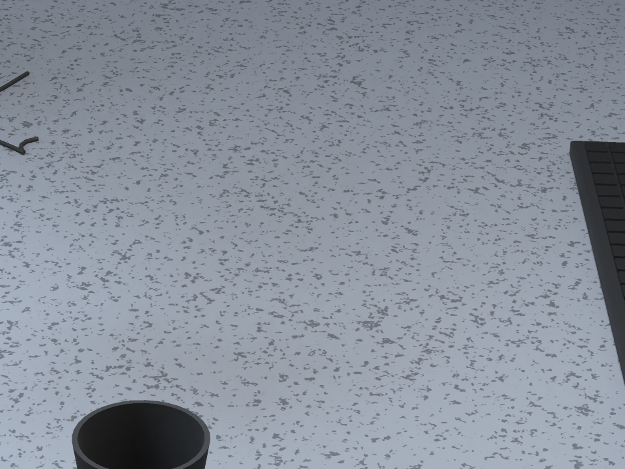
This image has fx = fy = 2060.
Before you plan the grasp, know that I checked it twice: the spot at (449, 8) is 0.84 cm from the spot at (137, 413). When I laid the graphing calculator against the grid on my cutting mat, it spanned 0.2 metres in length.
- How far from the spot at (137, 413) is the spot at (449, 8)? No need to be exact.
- It looks closer to 0.84 metres, so I'd double-check that 0.84 cm.
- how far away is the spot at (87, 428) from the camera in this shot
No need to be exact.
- Approx. 1.12 metres
